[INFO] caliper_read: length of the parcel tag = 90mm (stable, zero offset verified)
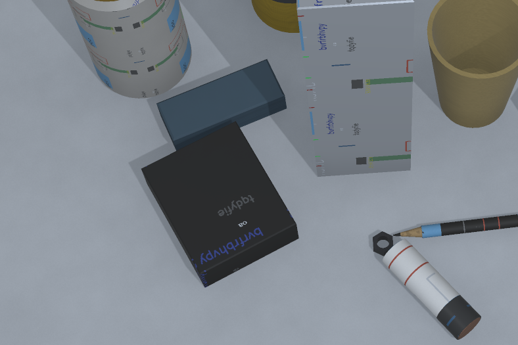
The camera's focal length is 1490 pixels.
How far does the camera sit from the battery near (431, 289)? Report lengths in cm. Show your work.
Physical span ≈ 7.3 cm
Edge pixels: (391, 247), (471, 330)
Apparent span = √((471 - 391)² + (330 - 247)²) = 115 px
Distance from the camera = focal length × physical span / apparent span = 1490 × 7.3 / 115 = 94.6 cm
